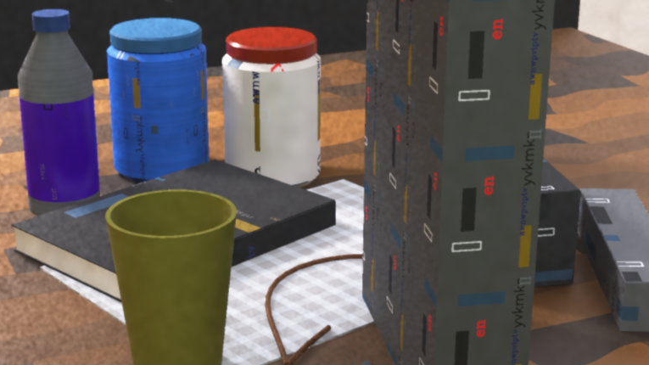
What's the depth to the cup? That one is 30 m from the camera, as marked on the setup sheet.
I think there's been a mix-up: it looks like 29.6 inches, not 30 m.
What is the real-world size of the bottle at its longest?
Roughly 6.5 inches
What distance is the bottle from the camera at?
Roughly 40.4 inches
